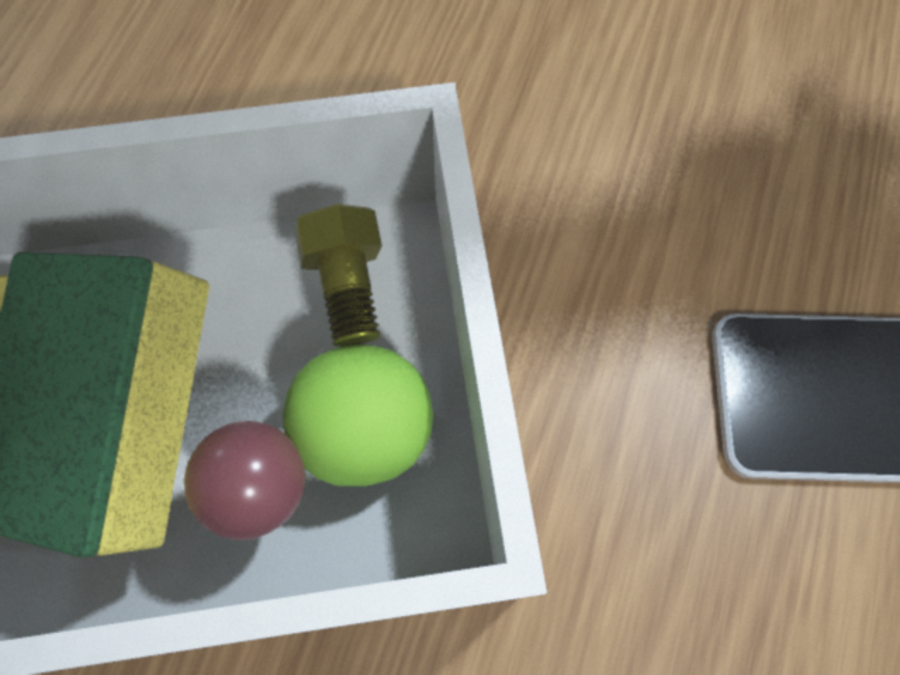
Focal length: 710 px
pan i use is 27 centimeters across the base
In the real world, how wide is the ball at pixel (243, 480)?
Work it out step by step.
Depth ≈ 25.2 cm
Endpoints: (184, 480), (304, 480)
Size in pixels = 304 − 184 = 120 px
Real size = depth × size in pixels / focal length = 25.2 × 120 / 710 = 4.3 cm
